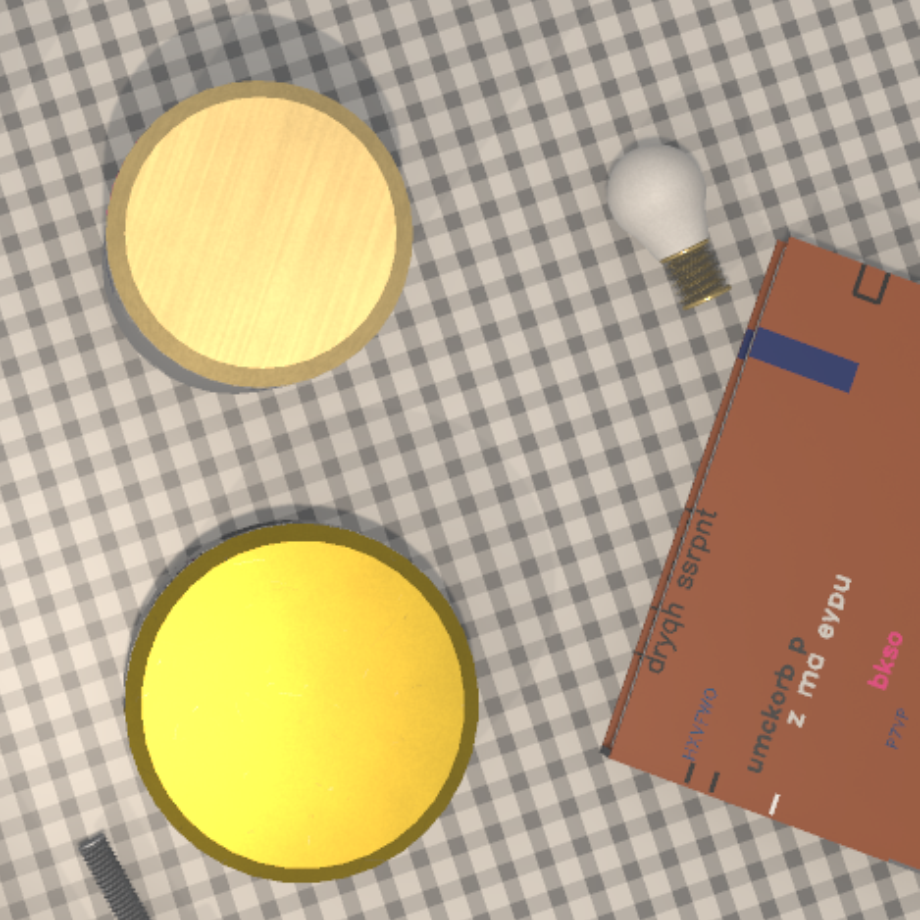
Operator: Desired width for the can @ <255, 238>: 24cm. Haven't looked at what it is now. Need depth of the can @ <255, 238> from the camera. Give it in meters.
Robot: 0.651 metres
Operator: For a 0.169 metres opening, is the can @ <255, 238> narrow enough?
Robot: yes
